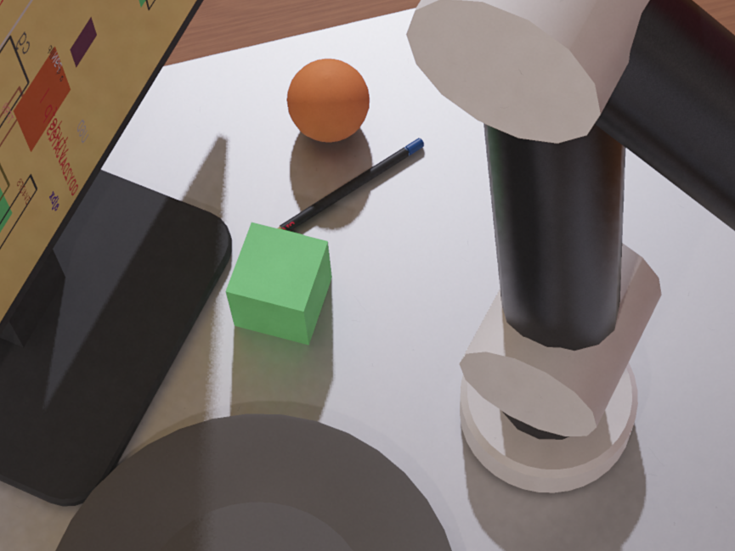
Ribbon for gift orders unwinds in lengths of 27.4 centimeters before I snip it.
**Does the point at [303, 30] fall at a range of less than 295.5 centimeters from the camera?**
Yes.

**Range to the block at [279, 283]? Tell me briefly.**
That's 99 centimeters.

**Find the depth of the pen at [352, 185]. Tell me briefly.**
Maybe 107.1 centimeters.

